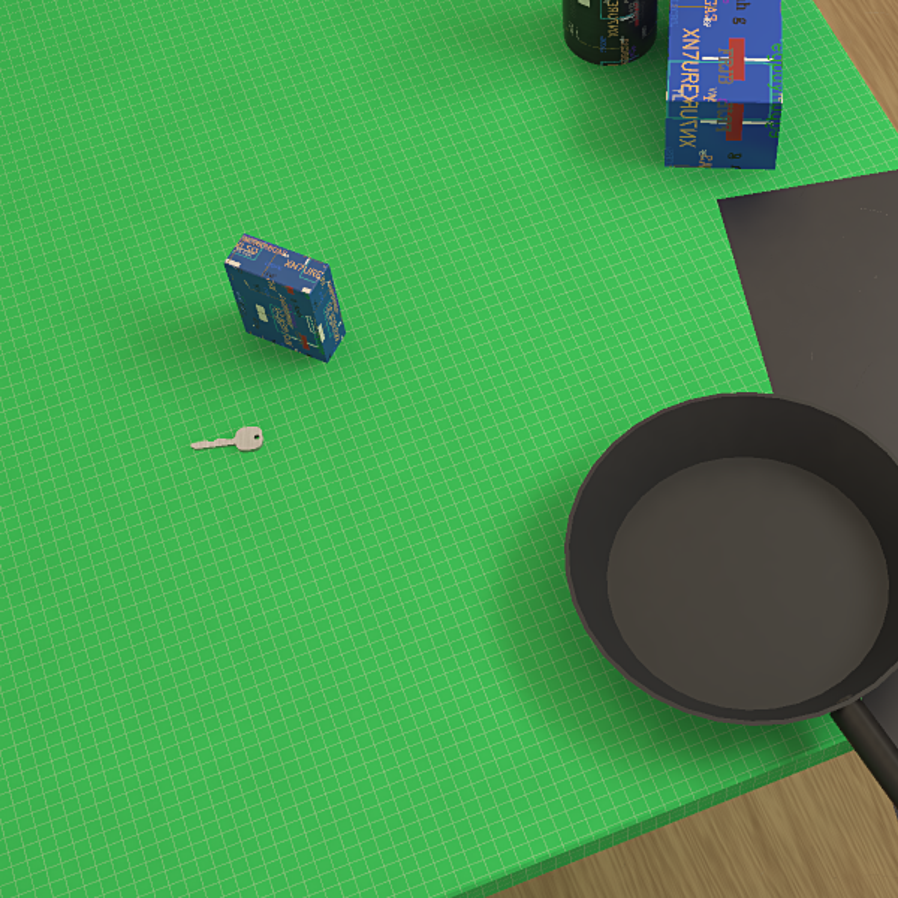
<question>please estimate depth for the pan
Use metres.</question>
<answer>1.186 m</answer>
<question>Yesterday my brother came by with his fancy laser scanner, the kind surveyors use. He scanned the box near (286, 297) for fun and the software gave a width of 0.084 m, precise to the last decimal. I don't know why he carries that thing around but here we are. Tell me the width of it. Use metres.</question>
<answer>0.084 m</answer>
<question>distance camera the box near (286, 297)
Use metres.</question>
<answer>1.23 m</answer>
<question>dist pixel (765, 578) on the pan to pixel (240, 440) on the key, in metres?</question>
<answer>0.377 m</answer>
